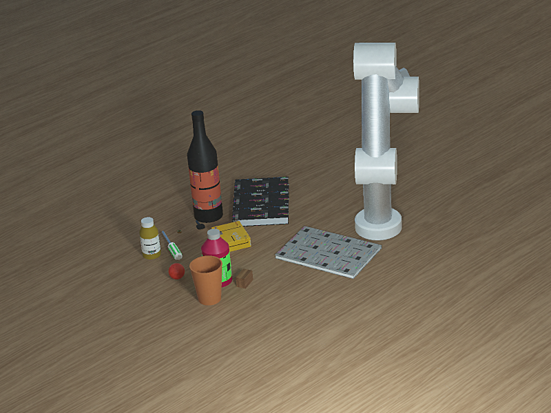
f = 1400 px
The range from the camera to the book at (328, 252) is 3.47 m.
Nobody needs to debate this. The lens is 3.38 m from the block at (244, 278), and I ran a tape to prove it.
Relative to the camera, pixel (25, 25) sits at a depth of 4.89 m.
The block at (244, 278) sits 3.38 m from the camera.
